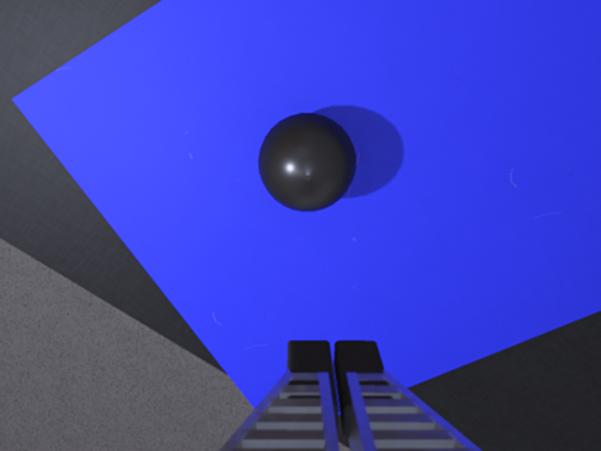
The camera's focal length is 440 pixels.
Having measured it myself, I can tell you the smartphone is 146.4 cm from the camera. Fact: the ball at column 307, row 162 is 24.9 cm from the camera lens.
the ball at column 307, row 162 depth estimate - 24.9 cm
